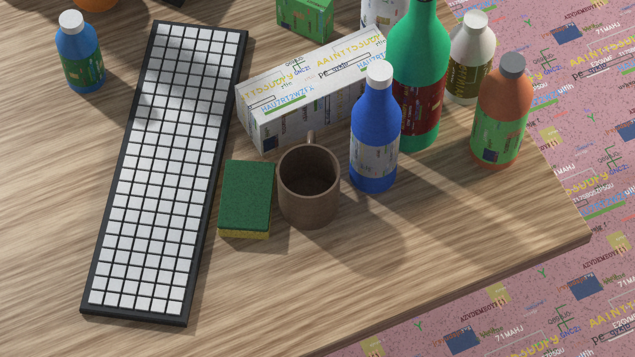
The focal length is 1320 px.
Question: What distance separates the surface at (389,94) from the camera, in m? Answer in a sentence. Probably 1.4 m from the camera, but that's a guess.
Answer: Along the camera's viewing axis, the surface at (389,94) is 1.5 m out.

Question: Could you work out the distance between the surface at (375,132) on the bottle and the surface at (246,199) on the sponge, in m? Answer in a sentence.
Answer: Measured point to point, the surface at (375,132) on the bottle and the surface at (246,199) on the sponge are 0.2 m apart.

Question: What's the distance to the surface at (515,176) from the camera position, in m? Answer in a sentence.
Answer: The z-distance from the camera to the surface at (515,176) is 1.7 m.

